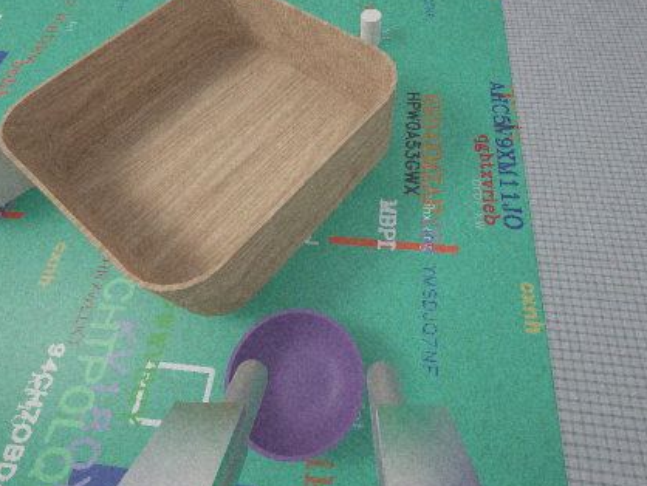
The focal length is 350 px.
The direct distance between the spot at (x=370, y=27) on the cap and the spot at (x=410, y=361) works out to 32.8 centimetres.
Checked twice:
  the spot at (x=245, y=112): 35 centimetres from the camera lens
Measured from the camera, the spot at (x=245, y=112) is 35 centimetres away.
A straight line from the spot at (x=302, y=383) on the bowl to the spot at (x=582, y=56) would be 156.7 centimetres long.
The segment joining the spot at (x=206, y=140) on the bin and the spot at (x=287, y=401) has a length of 24.5 centimetres.
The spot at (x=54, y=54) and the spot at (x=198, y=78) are 18.8 centimetres apart.
